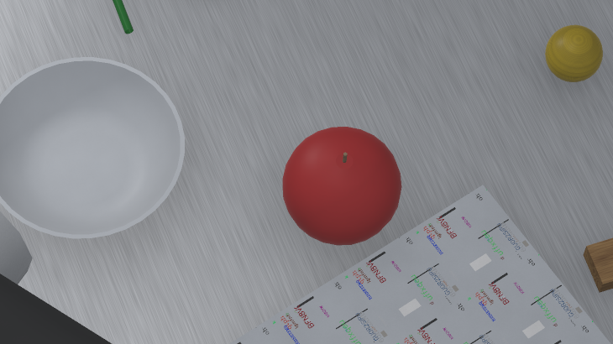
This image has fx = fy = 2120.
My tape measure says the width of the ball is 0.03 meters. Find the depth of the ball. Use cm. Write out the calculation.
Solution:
True size ≈ 3.0 cm, as given
Edge pixels: (545, 53), (602, 53)
Apparent size = 602 - 545 = 57 px
Depth = focal length · true size / apparent size = 2120 · 3.0 / 57 = 111.6 cm
